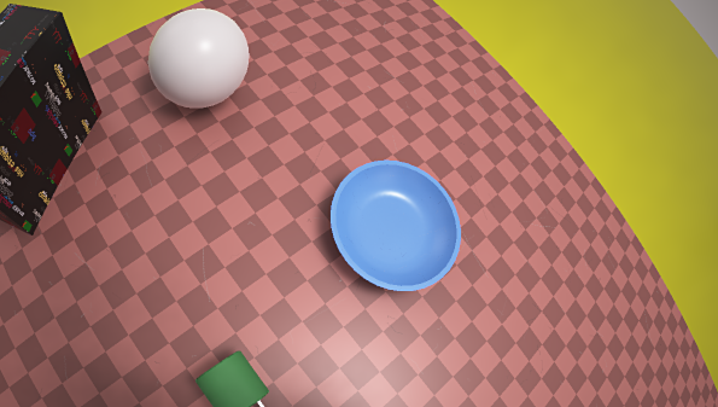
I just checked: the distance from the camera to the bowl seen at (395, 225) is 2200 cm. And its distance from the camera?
About 25 cm, going by the photo. Is 2200 cm a typo?
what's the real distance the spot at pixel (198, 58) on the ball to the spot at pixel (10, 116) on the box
10.4 cm
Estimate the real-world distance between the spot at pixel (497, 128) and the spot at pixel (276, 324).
22.5 cm
